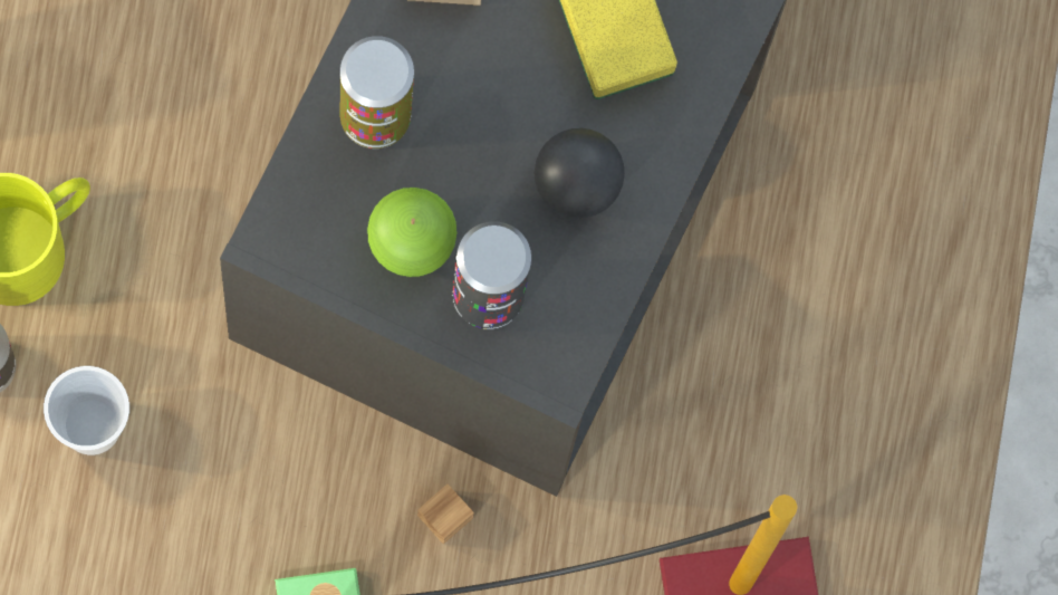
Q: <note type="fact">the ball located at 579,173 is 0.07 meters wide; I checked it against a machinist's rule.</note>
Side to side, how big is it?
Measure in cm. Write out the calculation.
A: Physical span ≈ 7.0 cm (from the question)
So the width is 7.0 cm.
